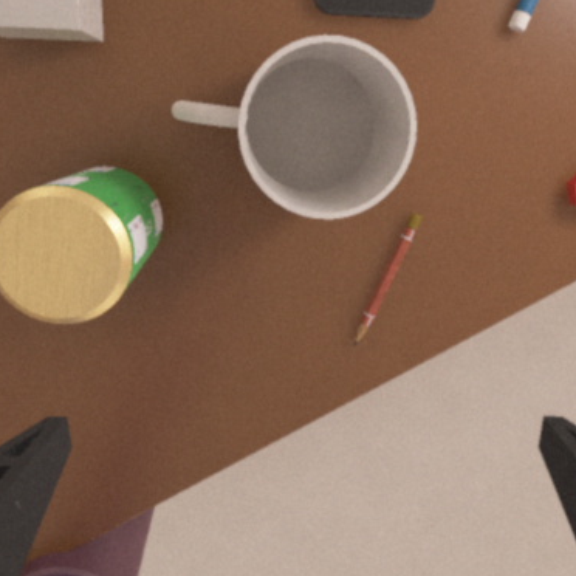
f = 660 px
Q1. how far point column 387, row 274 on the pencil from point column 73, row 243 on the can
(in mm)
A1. Taking depth into account, point column 387, row 274 on the pencil and point column 73, row 243 on the can are 211 millimeters apart.

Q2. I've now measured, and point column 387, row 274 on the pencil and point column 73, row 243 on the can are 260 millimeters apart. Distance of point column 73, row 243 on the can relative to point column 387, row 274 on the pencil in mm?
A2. Taking depth into account, point column 387, row 274 on the pencil and point column 73, row 243 on the can are 260 millimeters apart.

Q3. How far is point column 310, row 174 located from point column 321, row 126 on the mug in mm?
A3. The 3D distance between point column 321, row 126 on the mug and point column 310, row 174 comes to 38 millimeters.

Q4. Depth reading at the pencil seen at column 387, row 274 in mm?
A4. The distance from the camera to the pencil seen at column 387, row 274 is 544 millimeters.

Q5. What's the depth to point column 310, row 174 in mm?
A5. Along the camera's viewing axis, point column 310, row 174 is 524 millimeters out.

